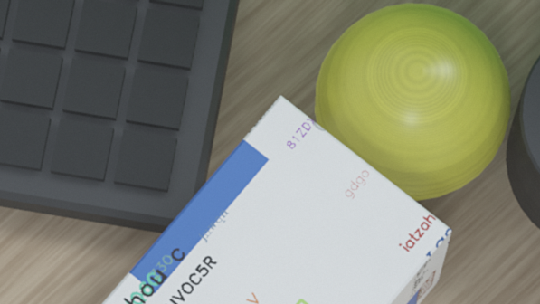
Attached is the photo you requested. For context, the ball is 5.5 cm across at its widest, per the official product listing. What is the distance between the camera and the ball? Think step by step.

Actual span = 5.5 cm, as given
Opposite edges: (344, 33), (496, 153)
Span in the image = sqrt((496 - 344)**2 + (153 - 33)**2) = 194 px
Focal length ~ 2290 px
Depth = focal length * actual span / span in the image = 2290 * 5.5 / 194 = 64.9 cm
